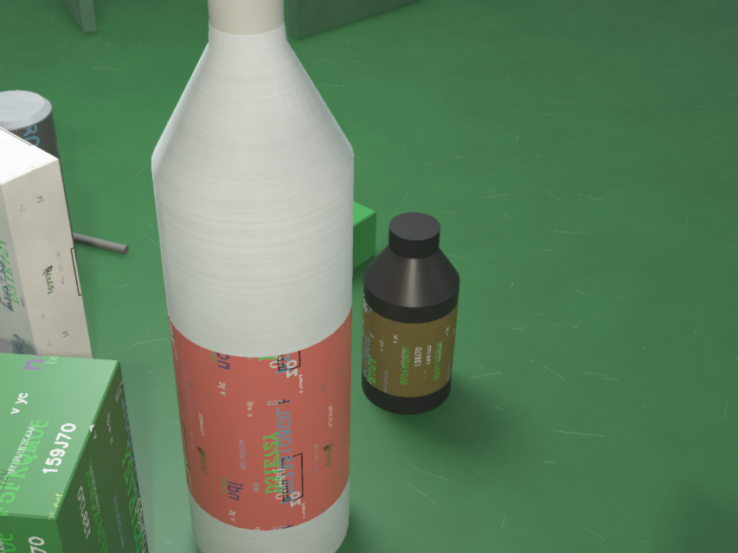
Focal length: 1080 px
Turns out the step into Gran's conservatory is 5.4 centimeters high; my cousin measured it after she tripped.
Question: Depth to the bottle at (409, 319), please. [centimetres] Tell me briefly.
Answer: It's 63 centimeters away.

